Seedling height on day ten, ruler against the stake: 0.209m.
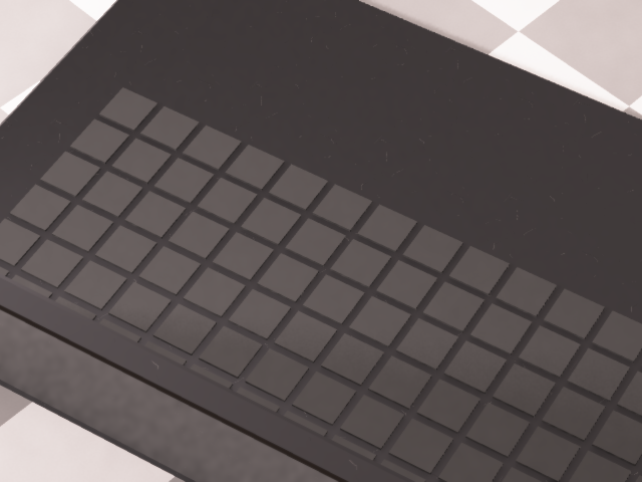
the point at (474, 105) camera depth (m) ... 0.809
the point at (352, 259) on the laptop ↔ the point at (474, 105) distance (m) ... 0.089
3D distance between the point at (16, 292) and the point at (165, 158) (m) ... 0.273
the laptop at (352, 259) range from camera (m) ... 0.761
